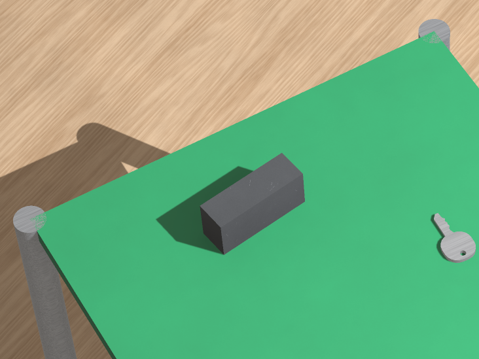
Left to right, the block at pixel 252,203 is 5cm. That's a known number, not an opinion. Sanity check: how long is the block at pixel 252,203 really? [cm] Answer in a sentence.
The longest visible dimension of the block at pixel 252,203 is 10cm.
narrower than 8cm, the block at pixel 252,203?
Yep.
